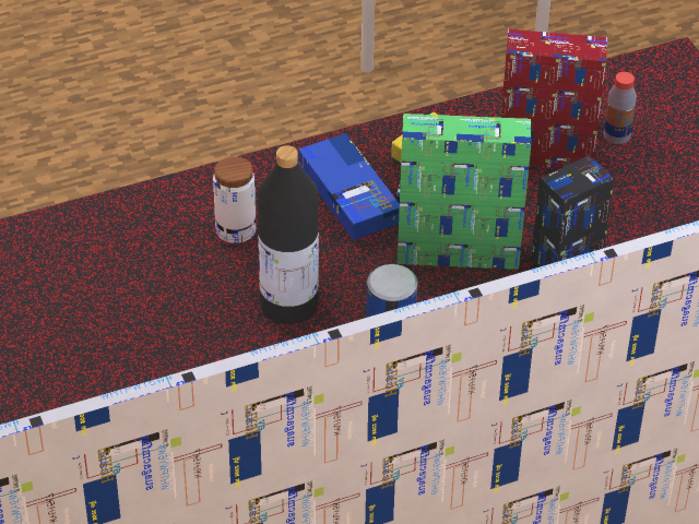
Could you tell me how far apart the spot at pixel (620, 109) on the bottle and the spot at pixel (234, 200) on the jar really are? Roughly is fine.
0.7 m
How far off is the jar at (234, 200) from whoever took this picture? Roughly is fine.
3.2 m
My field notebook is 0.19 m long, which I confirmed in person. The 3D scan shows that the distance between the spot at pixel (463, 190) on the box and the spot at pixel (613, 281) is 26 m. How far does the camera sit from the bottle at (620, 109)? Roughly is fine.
3.4 m
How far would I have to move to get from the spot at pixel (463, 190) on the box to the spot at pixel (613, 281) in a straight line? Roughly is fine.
It looks closer to 0.4 m, so I'd double-check that 26 m.
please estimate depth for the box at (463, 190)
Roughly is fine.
3.1 m
